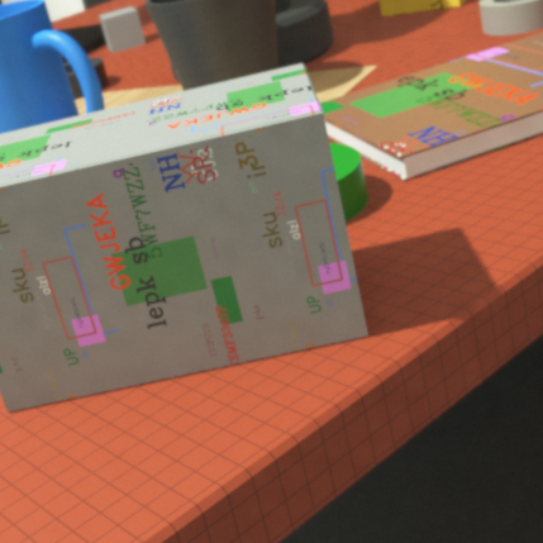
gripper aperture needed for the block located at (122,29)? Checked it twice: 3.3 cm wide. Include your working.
Actual size ≈ 3.3 cm, as given
So the width is 3.3 cm.
